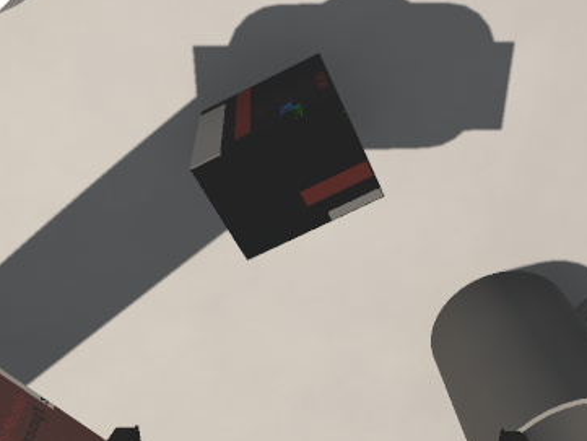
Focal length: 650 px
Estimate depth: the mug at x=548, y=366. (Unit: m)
The mug at x=548, y=366 is at a depth of 0.298 m.
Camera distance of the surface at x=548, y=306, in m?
The depth of the surface at x=548, y=306 is 0.341 m.
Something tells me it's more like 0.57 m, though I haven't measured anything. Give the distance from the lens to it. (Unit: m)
The range from the camera to the surface at x=548, y=306 is 0.341 m.
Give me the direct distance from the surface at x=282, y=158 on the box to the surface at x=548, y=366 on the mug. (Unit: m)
Taking depth into account, the surface at x=282, y=158 on the box and the surface at x=548, y=366 on the mug are 0.161 m apart.
